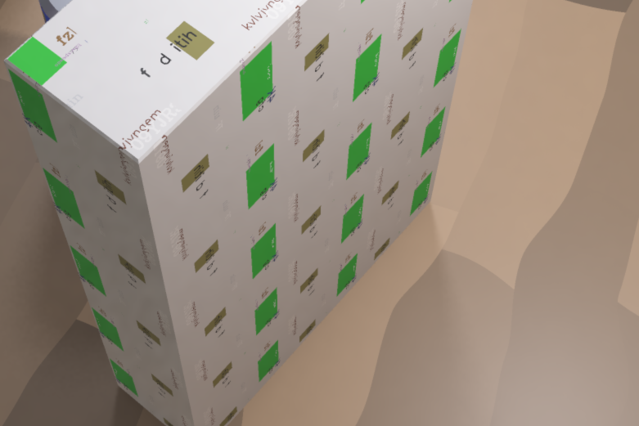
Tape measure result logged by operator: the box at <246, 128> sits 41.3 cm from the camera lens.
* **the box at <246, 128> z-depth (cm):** 41.3
